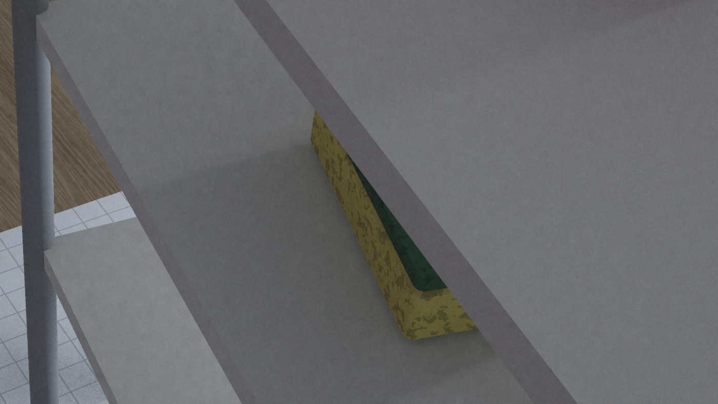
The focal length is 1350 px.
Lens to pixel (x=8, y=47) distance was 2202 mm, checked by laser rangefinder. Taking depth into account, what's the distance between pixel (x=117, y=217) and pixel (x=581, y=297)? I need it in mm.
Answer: about 828 mm
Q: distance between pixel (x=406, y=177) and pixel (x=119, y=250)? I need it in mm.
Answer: about 373 mm
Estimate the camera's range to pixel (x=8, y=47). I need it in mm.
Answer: 2202 mm
